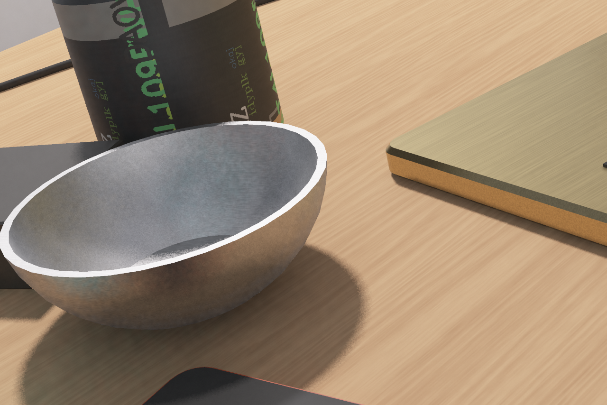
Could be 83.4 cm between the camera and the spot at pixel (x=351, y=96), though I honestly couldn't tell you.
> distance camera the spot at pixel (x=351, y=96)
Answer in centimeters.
48 cm
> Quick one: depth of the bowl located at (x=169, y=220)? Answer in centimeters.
37.4 cm
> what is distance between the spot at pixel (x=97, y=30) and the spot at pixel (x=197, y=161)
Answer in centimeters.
6.8 cm
